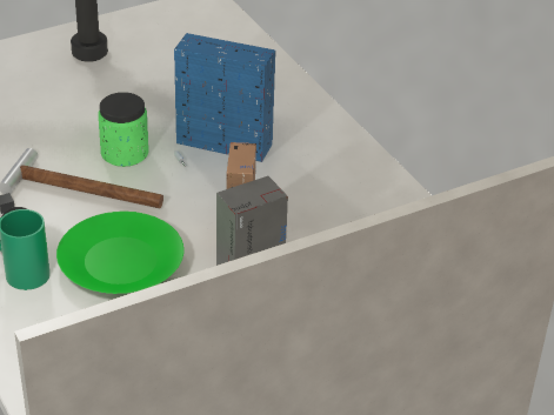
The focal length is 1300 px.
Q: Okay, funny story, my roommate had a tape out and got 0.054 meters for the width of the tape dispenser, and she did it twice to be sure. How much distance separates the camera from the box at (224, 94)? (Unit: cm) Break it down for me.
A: True size ≈ 17.6 cm
Edges: (175, 95), (272, 99)
Size in pixels = √((272 − 175)² + (99 − 95)²) = 97 px
Depth = focal length × true size ÷ size in pixels = 1300 × 17.6 ÷ 97 = 235.9 cm
